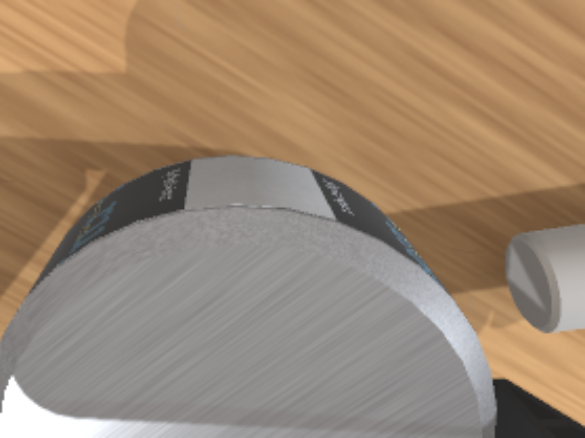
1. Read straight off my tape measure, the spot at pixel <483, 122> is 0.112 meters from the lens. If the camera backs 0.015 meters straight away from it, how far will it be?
That would be 0.127 meters.
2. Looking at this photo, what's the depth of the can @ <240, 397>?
That's 0.087 meters.
